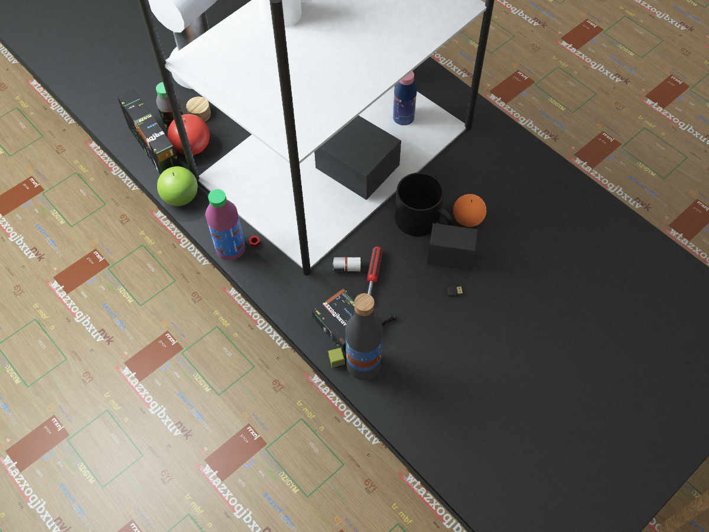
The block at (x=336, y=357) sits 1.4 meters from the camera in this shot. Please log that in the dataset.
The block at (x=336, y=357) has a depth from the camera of 1.4 meters.
